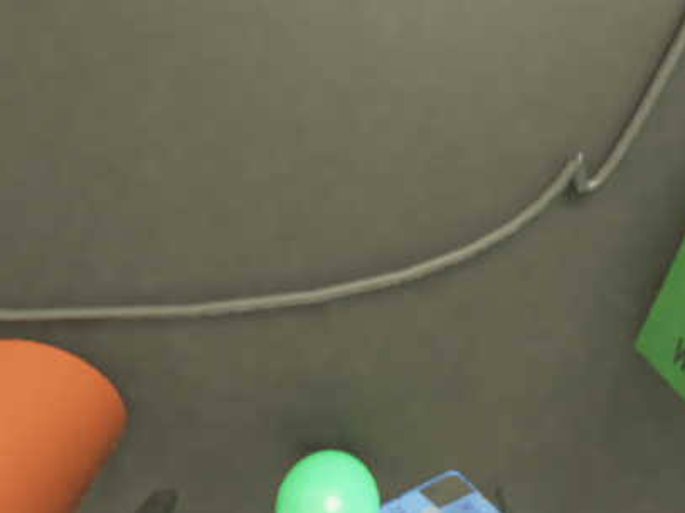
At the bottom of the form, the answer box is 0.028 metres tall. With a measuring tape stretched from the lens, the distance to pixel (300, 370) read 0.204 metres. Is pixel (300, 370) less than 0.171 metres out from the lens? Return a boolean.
False

